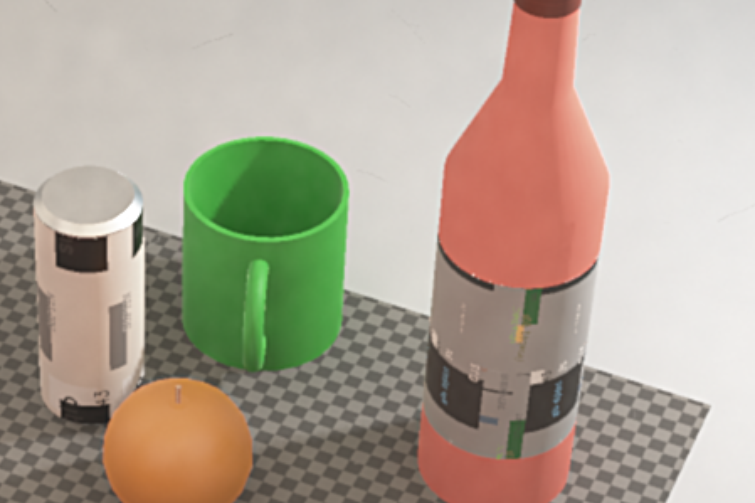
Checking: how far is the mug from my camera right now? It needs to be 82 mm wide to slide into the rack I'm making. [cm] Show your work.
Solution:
True size ≈ 8.3 cm
Edges: (184, 253), (345, 256)
Size in pixels = √((345 − 184)² + (256 − 253)²) = 161 px
Focal length ≈ 2610 px
Depth = focal length × true size / size in pixels = 2610 × 8.3 / 161 = 134.6 cm
